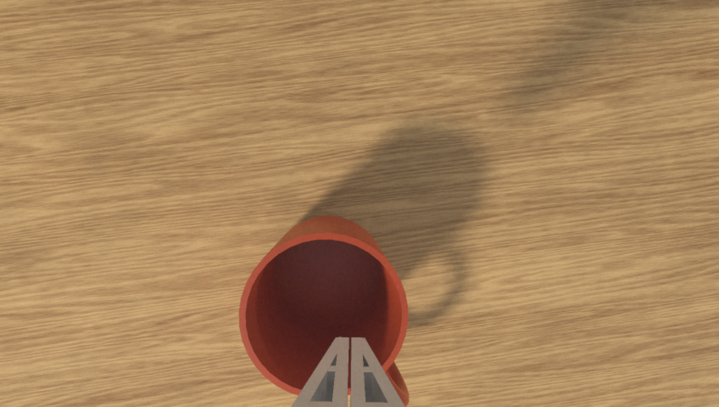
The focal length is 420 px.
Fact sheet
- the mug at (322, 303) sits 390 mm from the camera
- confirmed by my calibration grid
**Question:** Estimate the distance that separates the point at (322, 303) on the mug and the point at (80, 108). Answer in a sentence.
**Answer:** In the real scene, the point at (322, 303) on the mug and the point at (80, 108) are separated by 276 mm, point to point.

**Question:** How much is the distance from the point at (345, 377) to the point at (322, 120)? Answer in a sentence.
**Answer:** A string stretched from the point at (345, 377) to the point at (322, 120) would measure 275 mm.

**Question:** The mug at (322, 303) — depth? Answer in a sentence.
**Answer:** The camera is separated from the mug at (322, 303) by 390 mm.

